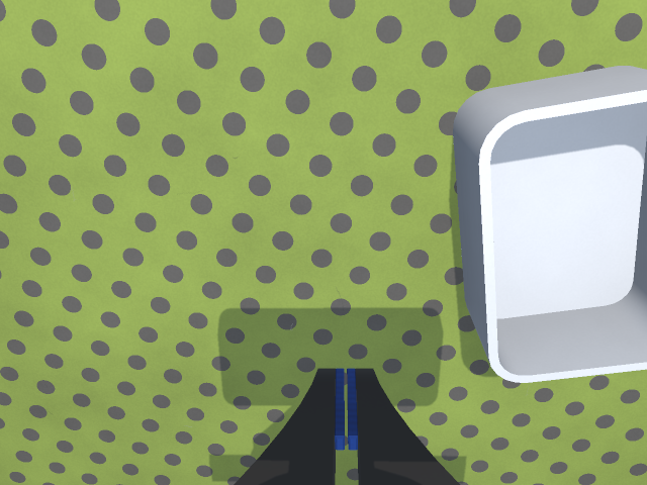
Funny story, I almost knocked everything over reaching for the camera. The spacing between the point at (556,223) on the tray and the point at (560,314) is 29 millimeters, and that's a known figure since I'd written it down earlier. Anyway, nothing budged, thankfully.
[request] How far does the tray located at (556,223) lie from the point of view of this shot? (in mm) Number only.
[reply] 138
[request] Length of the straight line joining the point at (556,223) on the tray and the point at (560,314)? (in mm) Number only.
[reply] 29
